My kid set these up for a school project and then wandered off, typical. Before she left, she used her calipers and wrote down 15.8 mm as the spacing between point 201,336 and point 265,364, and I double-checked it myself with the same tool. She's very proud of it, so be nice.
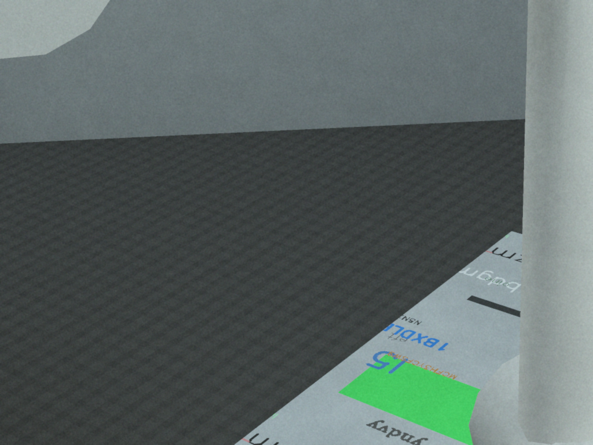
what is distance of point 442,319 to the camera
103.8 centimetres.
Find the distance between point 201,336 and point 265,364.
About 15.8 centimetres, going by the photo. Is 15.8 mm a typo?
